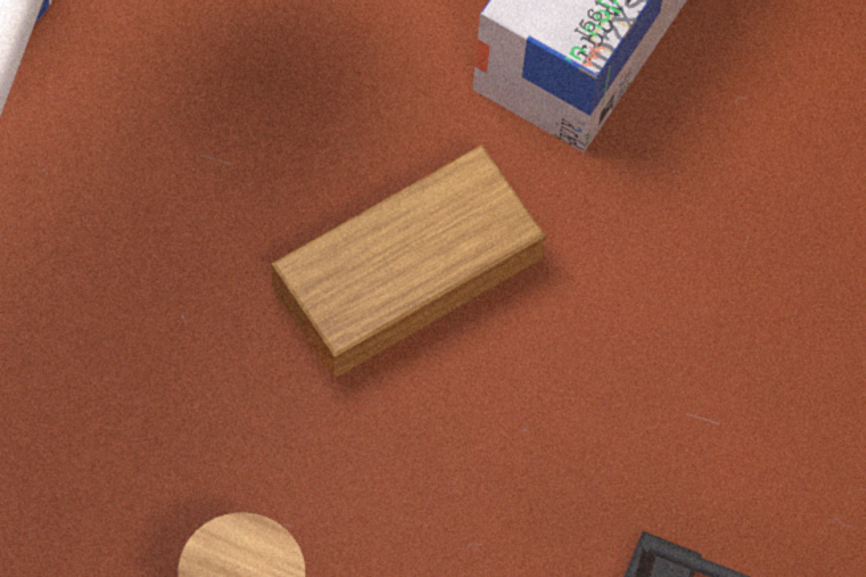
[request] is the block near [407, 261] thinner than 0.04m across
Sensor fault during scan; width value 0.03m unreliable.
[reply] no
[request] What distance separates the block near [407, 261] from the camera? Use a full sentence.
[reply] The camera sees the block near [407, 261] at a depth of 1.81m.
